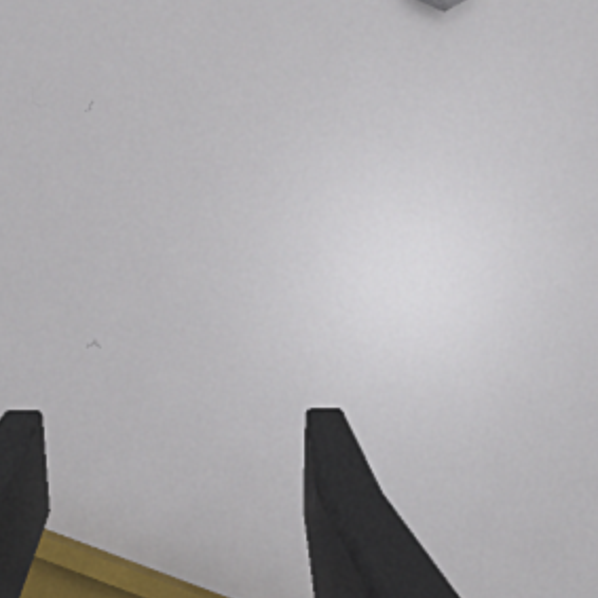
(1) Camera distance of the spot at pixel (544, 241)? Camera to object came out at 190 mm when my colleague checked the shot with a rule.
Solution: 190 mm
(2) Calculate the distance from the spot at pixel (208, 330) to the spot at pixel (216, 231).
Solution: about 22 mm
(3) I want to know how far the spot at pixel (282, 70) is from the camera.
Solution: about 196 mm
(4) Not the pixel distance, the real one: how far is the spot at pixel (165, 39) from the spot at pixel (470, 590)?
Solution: about 138 mm
